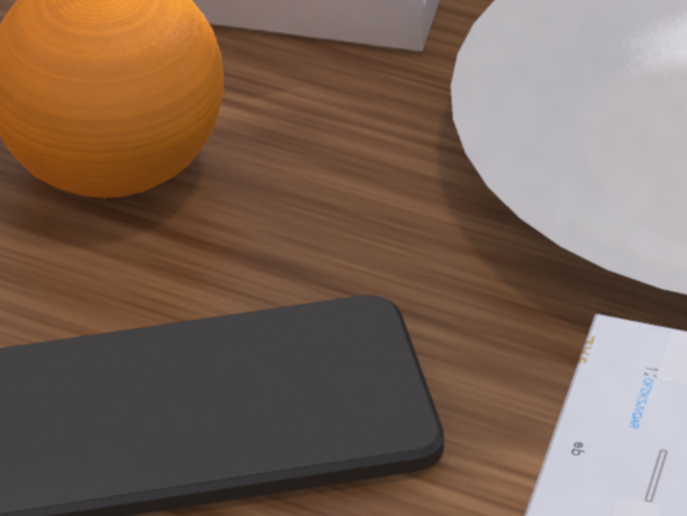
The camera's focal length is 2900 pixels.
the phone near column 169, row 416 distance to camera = 81.8 cm
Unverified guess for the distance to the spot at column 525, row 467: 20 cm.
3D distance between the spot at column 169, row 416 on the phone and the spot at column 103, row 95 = 10.4 cm
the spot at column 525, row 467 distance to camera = 81.4 cm
